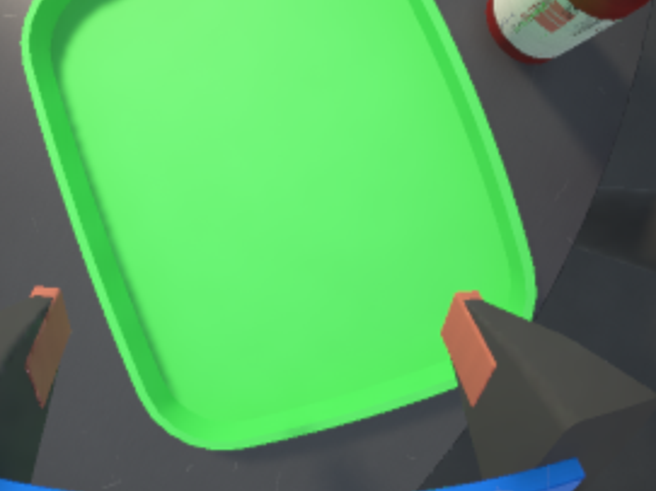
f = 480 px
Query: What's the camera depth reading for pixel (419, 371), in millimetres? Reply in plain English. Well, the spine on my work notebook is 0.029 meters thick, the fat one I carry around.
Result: Pixel (419, 371) is at a depth of 250 millimetres.
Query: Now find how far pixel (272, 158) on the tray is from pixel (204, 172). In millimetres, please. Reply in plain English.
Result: Measured point to point, pixel (272, 158) on the tray and pixel (204, 172) are 36 millimetres apart.
